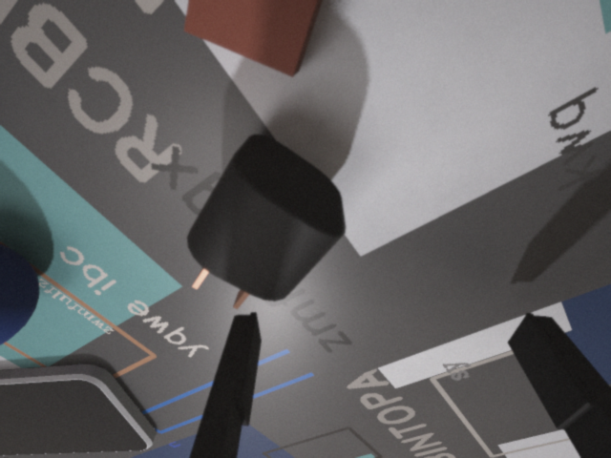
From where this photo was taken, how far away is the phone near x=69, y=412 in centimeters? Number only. 15.5
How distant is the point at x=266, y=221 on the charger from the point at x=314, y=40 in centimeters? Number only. 4.9
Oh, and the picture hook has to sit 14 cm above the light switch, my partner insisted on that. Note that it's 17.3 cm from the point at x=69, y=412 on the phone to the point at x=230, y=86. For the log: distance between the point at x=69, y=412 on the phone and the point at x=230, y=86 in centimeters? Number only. 17.3
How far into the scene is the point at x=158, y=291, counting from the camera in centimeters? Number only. 11.5
